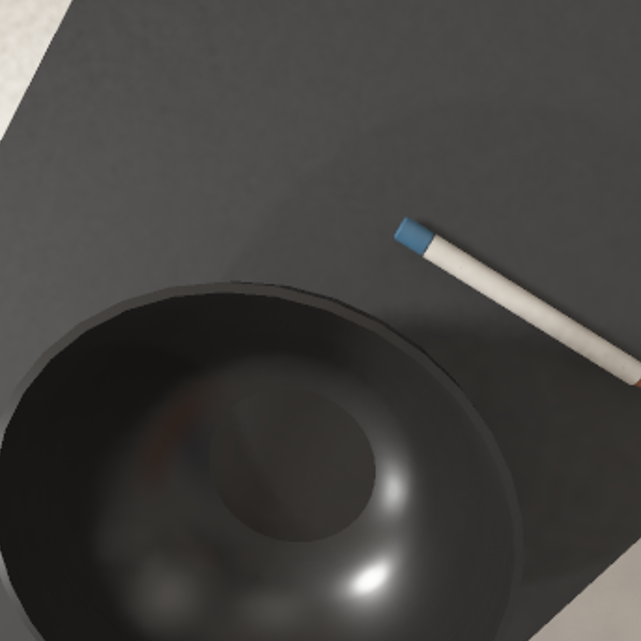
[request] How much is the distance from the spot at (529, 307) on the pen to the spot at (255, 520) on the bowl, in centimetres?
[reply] approx. 15.5 cm
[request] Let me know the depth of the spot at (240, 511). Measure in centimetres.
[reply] approx. 29.4 cm
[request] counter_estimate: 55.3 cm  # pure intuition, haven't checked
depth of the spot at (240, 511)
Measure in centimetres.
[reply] approx. 29.4 cm
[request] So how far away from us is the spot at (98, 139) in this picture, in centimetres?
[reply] approx. 27.4 cm
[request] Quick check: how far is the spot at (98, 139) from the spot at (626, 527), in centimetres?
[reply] approx. 27.4 cm
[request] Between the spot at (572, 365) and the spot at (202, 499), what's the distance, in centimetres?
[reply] approx. 17.3 cm
